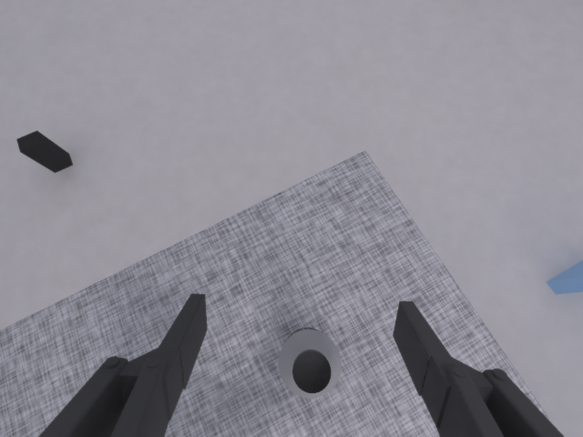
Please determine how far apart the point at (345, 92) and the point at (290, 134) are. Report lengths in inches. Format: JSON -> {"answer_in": 14.8}
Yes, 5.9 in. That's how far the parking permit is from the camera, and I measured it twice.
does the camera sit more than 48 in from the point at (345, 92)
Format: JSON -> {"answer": true}
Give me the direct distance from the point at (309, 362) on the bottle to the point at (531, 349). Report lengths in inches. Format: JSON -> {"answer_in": 54.7}
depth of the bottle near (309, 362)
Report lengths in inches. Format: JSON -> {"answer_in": 9.6}
